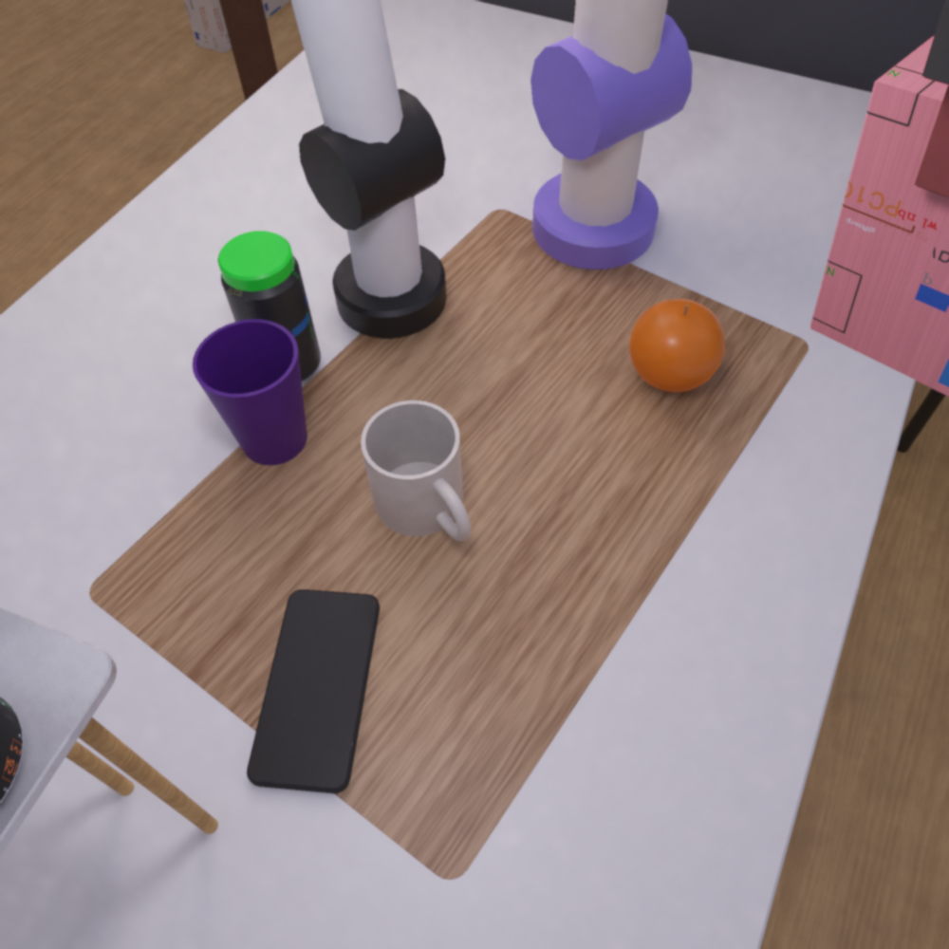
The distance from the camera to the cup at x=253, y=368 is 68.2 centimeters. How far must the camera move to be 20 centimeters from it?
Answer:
That would be 48.2 centimeters.
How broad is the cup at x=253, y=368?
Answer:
7.3 centimeters
